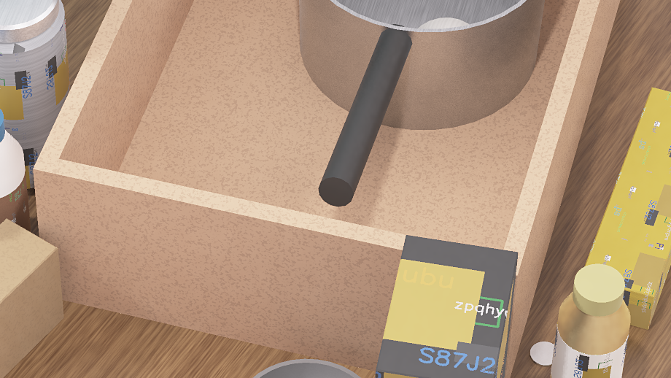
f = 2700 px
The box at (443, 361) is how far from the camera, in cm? approx. 148 centimeters
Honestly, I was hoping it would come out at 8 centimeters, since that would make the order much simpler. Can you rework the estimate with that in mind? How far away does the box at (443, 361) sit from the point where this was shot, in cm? approx. 148 centimeters
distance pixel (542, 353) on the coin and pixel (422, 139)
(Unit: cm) approx. 20 centimeters
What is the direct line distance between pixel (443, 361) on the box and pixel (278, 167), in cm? approx. 34 centimeters
